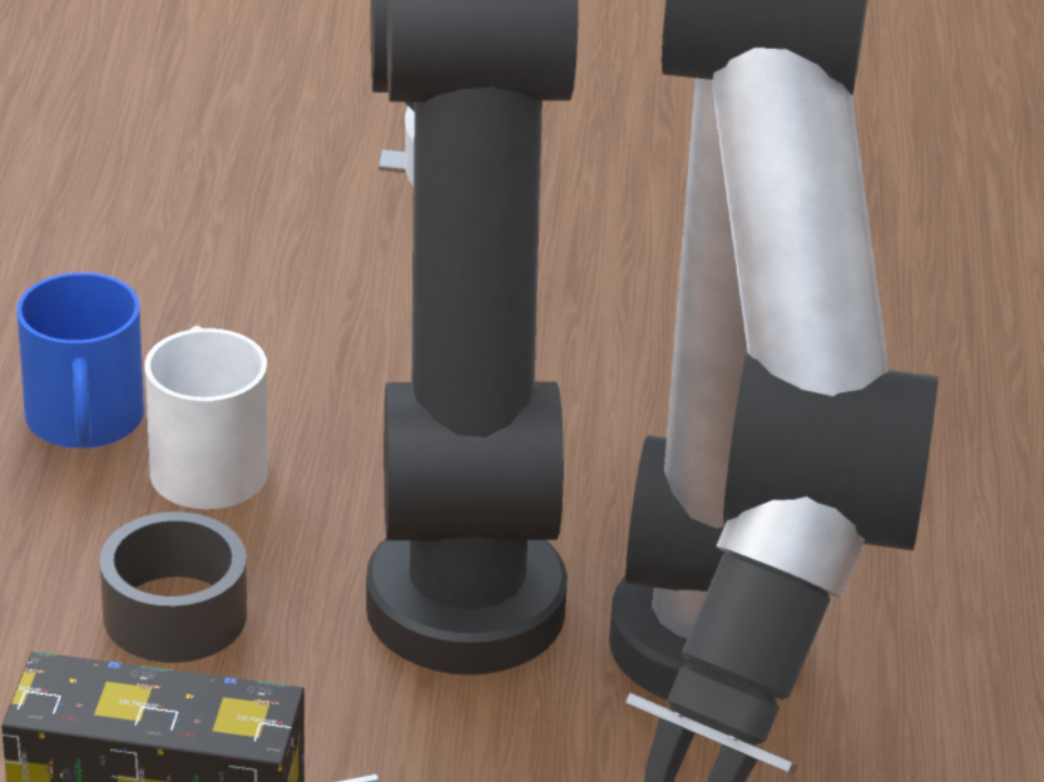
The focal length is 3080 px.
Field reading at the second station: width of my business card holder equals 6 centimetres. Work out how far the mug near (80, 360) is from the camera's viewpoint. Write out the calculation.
True span ≈ 8.2 cm
Edges: (22, 364), (140, 355)
Span in pixels = √((140 − 22)² + (364 − 355)²) = 118 px
Depth = focal length × true span ÷ span in pixels = 3080 × 8.2 ÷ 118 = 214.0 cm
